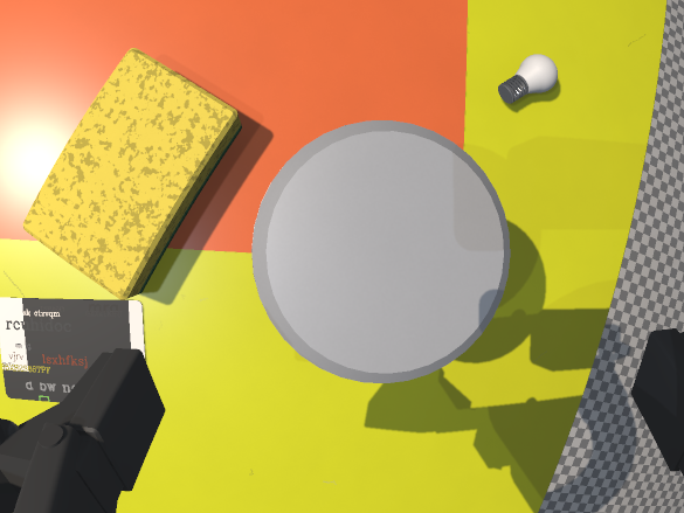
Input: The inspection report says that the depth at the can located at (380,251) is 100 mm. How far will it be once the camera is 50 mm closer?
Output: 50 mm
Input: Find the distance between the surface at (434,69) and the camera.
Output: 185 mm
